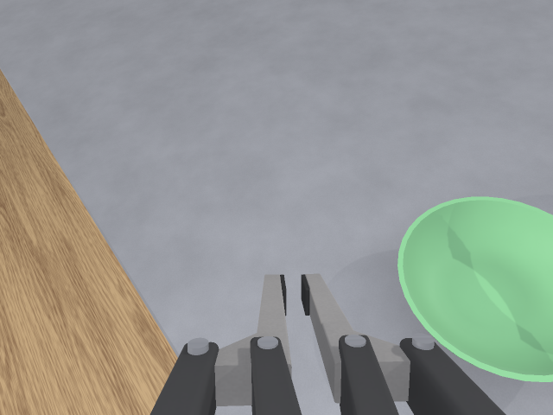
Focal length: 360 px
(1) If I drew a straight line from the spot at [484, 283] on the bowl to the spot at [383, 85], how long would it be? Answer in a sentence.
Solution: From the spot at [484, 283] on the bowl to the spot at [383, 85] it is 0.227m.
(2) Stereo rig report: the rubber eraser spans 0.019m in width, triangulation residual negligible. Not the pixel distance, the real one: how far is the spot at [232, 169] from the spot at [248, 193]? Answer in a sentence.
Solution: Measured point to point, the spot at [232, 169] and the spot at [248, 193] are 0.035m apart.
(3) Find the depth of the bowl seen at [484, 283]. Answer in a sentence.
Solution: The camera is separated from the bowl seen at [484, 283] by 0.233m.
